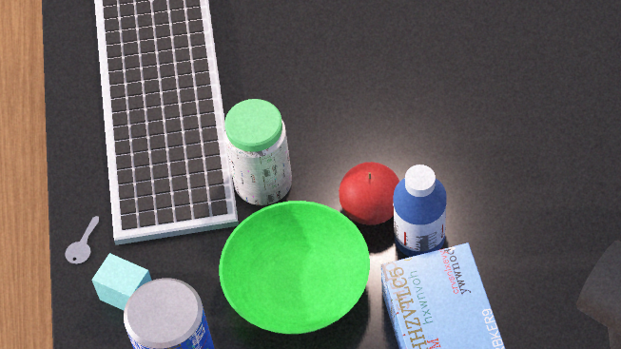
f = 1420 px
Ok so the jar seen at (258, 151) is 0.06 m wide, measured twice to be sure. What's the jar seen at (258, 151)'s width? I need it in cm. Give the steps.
Actual size = 6.0 cm (given)
There's nothing to calculate: the width is 6.0 cm.
